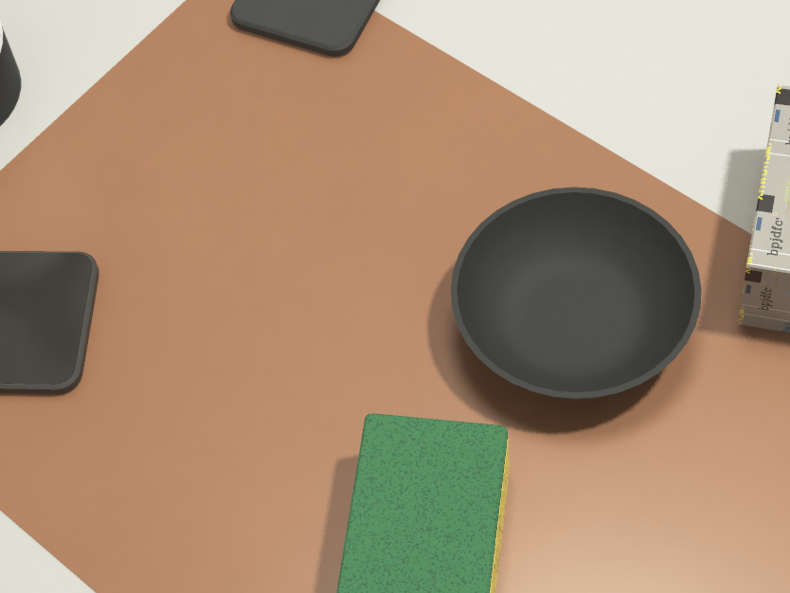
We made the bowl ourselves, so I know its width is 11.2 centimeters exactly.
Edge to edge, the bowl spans 11.2 centimeters.
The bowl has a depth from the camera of 87.8 centimeters.
